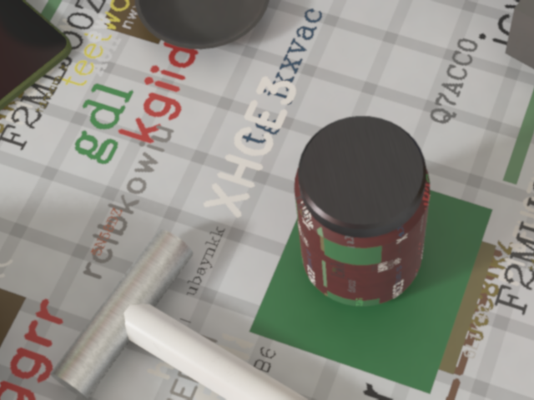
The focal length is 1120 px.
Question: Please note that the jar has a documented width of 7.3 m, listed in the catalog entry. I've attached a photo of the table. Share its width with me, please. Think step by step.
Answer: 7.3 m can't be right, so I'll go by the picture.
Depth ≈ 62.6 cm
Opposite edges: (296, 211), (427, 211)
Size in the image = 427 − 296 = 131 px
Real size = depth × size in the image ÷ focal length = 62.6 × 131 ÷ 1120 = 7.3 cm
